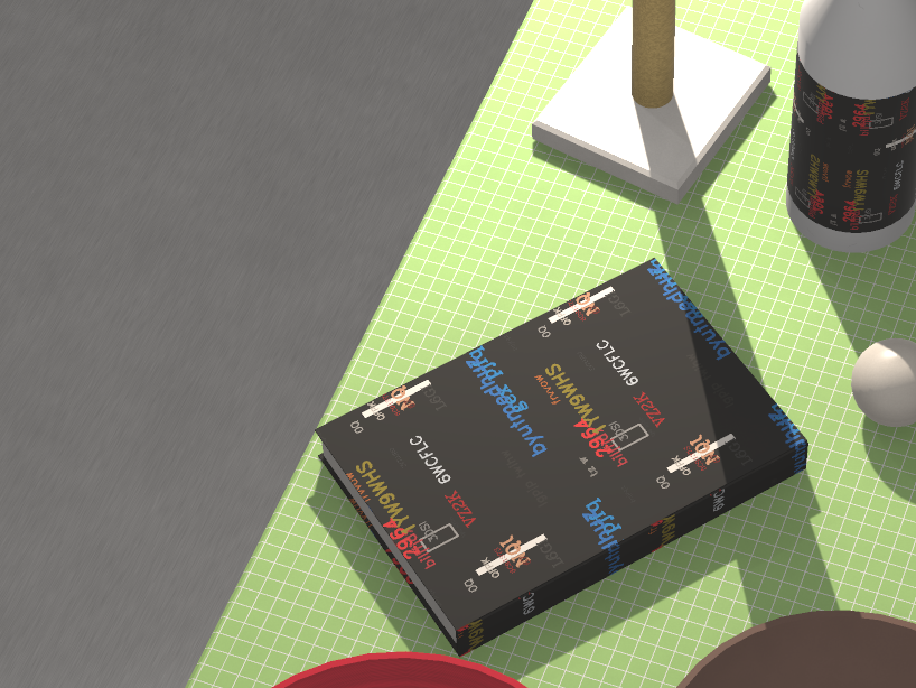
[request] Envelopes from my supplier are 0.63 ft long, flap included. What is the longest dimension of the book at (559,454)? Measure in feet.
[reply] Looks like 0.6 ft.
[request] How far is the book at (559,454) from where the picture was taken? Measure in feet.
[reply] Estimated at 4.2 ft.
